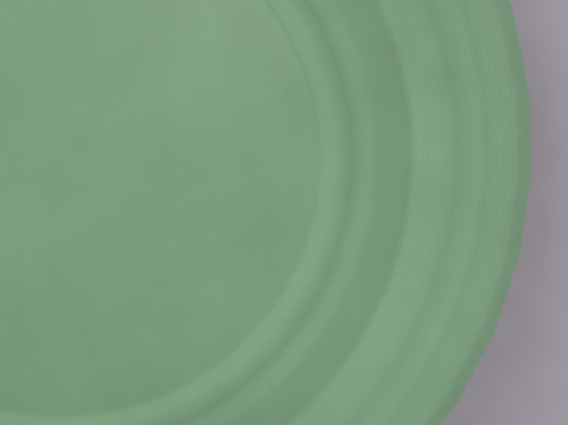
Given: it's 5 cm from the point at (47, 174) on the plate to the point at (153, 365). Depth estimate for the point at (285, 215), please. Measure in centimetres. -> roughly 26.2 centimeters
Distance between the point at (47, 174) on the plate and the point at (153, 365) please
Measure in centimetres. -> 5 centimeters
